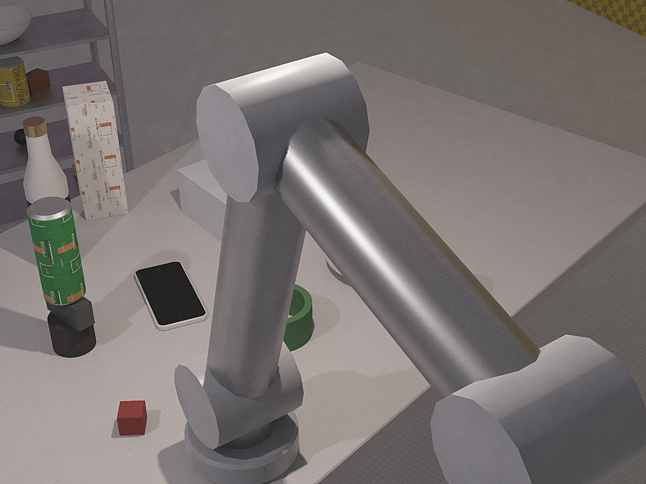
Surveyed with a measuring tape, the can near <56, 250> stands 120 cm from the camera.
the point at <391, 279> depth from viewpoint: 71.2 cm
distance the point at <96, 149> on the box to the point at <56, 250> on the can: 34.5 cm
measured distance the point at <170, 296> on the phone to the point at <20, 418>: 27.8 cm
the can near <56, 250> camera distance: 120 cm
